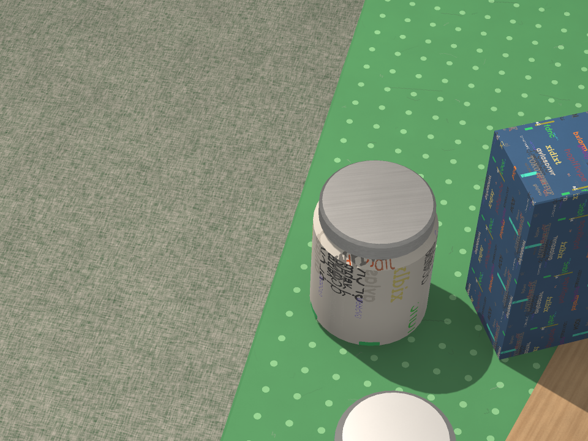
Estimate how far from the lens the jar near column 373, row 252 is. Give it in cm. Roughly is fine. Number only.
85
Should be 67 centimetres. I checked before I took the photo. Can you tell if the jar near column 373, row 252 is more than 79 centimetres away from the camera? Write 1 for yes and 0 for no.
0
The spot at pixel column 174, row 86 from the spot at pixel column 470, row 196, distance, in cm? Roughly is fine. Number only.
108
